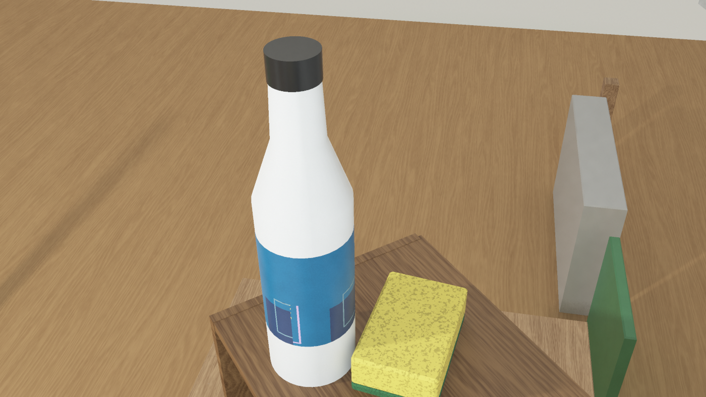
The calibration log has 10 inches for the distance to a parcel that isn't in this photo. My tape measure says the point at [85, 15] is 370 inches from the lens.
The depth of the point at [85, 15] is 370 inches.
